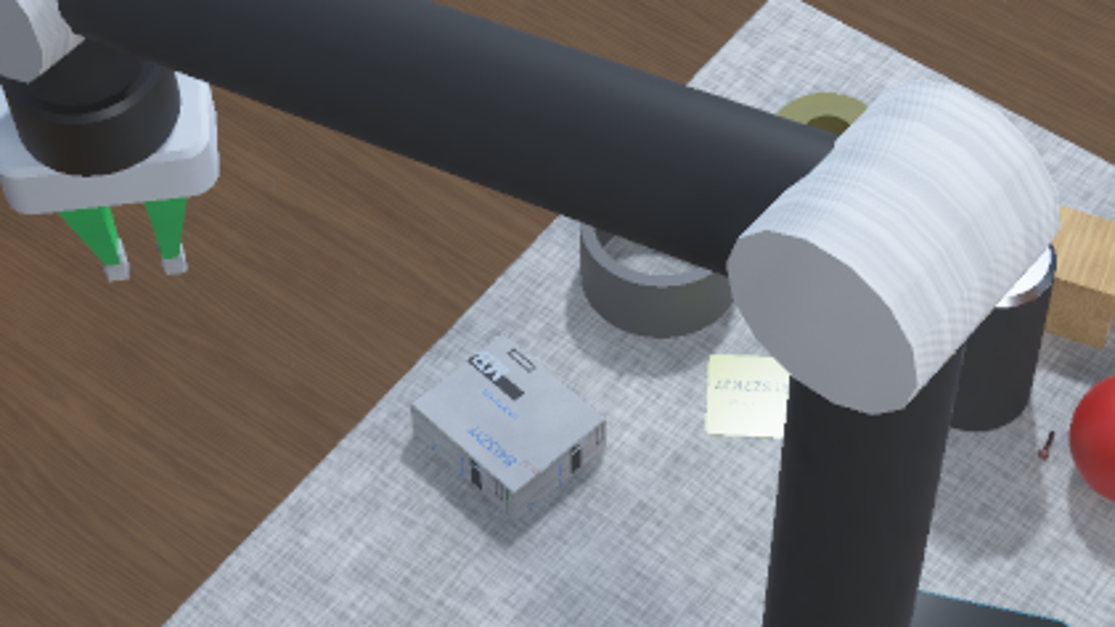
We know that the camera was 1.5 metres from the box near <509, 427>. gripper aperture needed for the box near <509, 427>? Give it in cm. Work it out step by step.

Depth ≈ 150.0 cm (as stated)
Edge pixels: (451, 374), (568, 477)
Size in pixels = sqrt((568 - 451)^2 + (477 - 374)^2) = 156 px
Focal length ≈ 2790 px
Physical size = depth * size in pixels / focal length = 150.0 * 156 / 2790 = 8.4 cm
